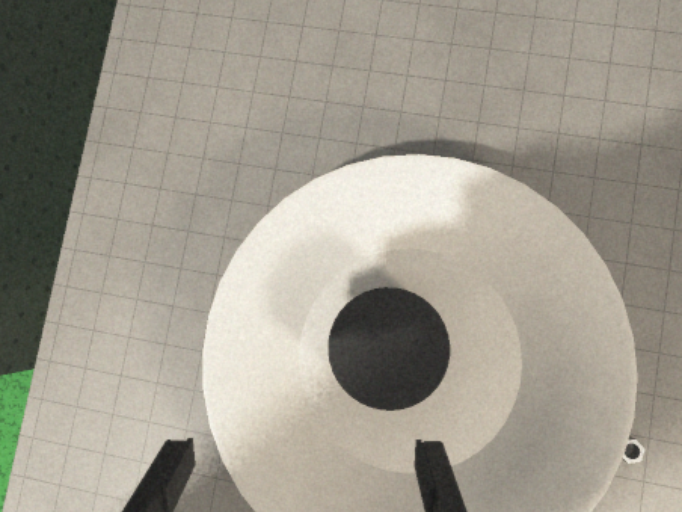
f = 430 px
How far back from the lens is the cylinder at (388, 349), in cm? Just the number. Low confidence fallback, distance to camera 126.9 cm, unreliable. 17.3
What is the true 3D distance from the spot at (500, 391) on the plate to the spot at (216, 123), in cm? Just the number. 19.1
